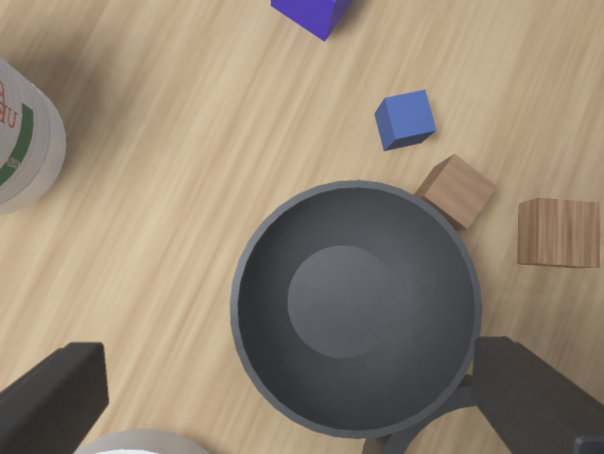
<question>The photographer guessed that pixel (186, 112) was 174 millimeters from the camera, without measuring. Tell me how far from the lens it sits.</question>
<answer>Around 213 millimeters.</answer>
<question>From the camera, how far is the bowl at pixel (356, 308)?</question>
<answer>Around 205 millimeters.</answer>
